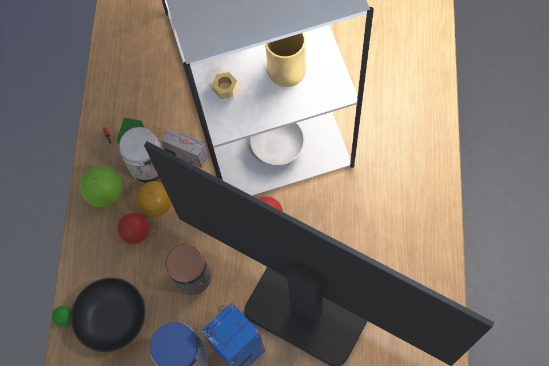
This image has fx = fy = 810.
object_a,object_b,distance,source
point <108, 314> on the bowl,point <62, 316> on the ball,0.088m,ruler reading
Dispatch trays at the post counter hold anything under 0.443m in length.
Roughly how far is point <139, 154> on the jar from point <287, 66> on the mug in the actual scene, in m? 0.387m
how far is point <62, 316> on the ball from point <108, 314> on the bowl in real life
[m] 0.088m
